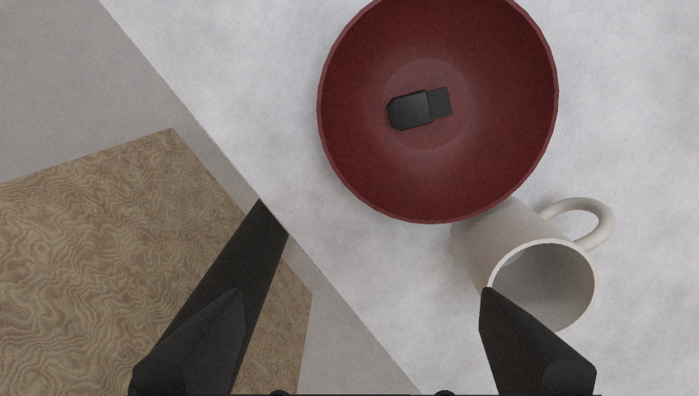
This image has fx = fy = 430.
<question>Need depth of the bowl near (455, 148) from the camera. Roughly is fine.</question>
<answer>roughly 0.35 meters</answer>
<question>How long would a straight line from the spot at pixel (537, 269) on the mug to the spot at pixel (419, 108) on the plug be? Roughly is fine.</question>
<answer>roughly 0.16 meters</answer>
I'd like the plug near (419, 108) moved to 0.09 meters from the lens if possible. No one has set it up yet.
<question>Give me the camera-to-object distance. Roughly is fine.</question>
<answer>roughly 0.33 meters</answer>
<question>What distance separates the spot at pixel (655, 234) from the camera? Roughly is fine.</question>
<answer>roughly 0.37 meters</answer>
